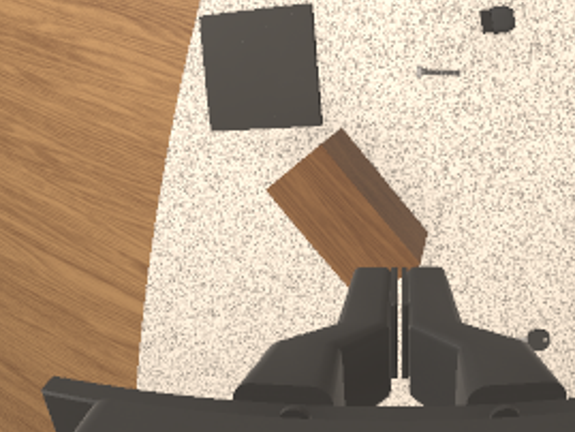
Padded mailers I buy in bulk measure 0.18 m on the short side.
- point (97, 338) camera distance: 1.822 m
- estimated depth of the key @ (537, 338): 0.498 m
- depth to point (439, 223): 0.494 m
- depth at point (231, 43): 0.494 m
